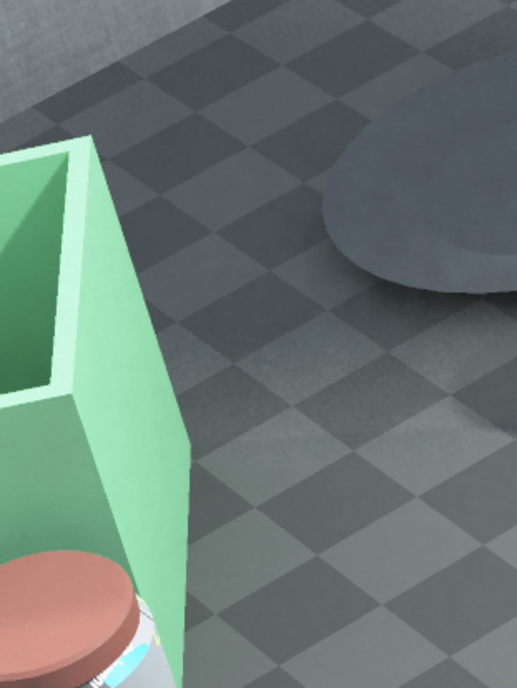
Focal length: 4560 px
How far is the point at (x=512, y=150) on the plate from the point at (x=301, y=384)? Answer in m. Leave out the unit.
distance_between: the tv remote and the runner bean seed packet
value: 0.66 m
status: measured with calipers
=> 0.19
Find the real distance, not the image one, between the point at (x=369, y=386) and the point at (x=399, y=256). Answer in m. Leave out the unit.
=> 0.09
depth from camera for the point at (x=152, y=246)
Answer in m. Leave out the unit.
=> 2.24
